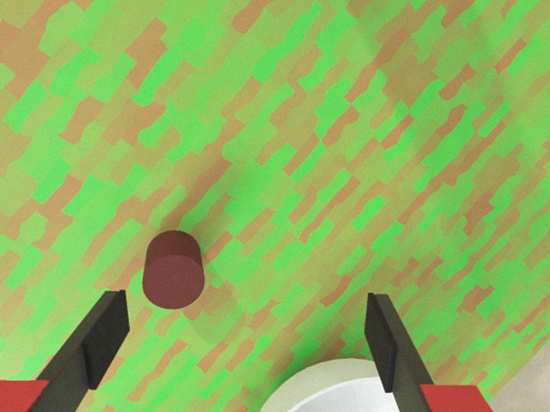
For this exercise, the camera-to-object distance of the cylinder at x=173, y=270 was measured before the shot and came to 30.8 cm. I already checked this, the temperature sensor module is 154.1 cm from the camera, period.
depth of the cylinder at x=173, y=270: 30.8 cm
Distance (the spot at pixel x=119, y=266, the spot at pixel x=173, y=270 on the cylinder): 7.2 cm
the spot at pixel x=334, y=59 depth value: 34.1 cm
